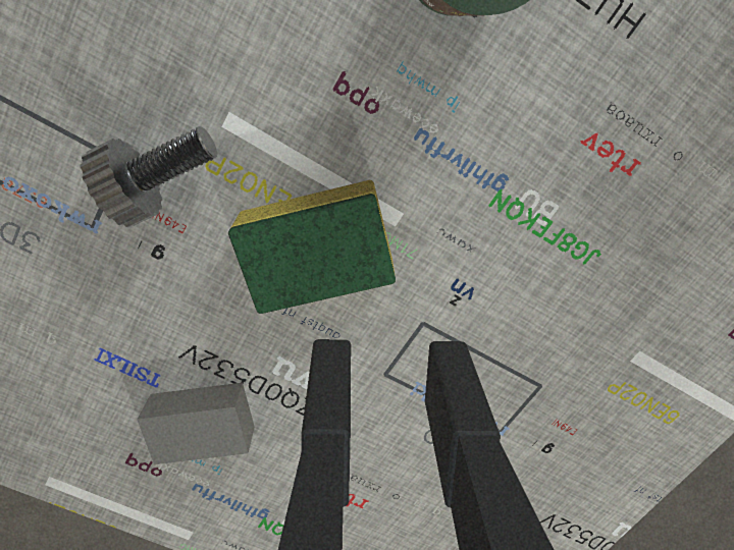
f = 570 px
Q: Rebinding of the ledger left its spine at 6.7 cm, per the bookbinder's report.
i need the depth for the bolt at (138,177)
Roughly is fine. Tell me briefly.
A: The bolt at (138,177) is at a depth of 32 cm.
